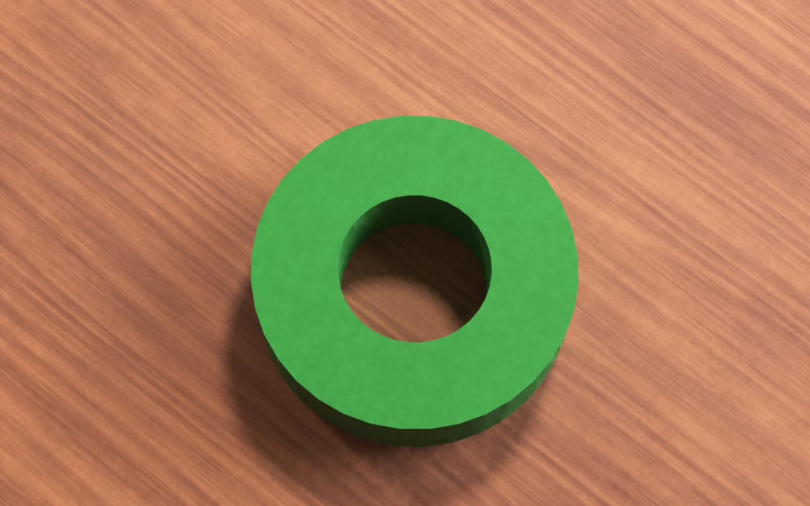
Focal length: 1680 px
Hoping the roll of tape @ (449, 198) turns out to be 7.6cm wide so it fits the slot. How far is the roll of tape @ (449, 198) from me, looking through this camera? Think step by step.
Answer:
Physical size ≈ 6.8 cm
Edges: (259, 224), (564, 336)
Size in pixels = √((564 − 259)² + (336 − 224)²) = 325 px
Depth = focal length × physical size ÷ size in pixels = 1680 × 6.8 ÷ 325 = 35.2 cm
